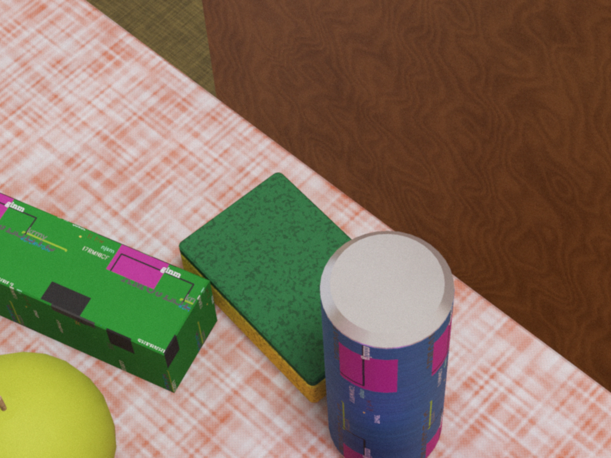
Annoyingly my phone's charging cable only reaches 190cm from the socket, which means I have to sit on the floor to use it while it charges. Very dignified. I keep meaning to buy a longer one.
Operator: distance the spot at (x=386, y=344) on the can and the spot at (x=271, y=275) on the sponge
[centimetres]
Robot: 15
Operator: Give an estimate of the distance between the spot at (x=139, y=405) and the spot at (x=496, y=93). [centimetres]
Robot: 30.1
